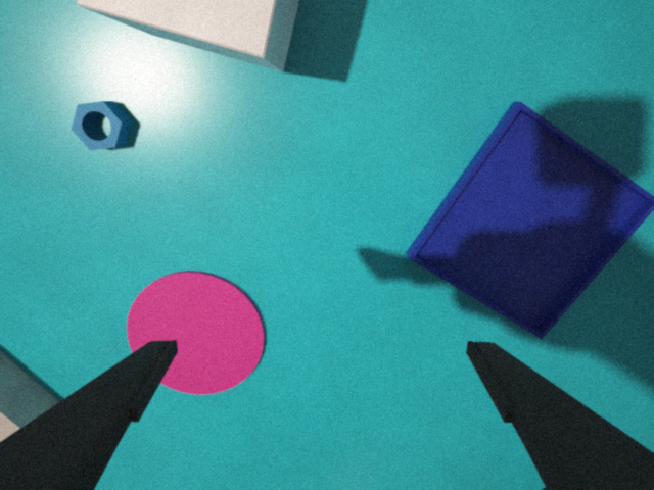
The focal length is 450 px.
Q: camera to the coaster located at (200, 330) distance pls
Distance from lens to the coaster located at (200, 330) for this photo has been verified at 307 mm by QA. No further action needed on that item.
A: The depth of the coaster located at (200, 330) is 307 mm.
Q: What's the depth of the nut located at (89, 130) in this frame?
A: Measured from the camera, the nut located at (89, 130) is 264 mm away.
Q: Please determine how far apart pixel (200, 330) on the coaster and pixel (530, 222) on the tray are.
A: The 3D distance between pixel (200, 330) on the coaster and pixel (530, 222) on the tray comes to 230 mm.
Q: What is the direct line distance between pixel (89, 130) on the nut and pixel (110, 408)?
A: In the real scene, pixel (89, 130) on the nut and pixel (110, 408) are separated by 212 mm, point to point.
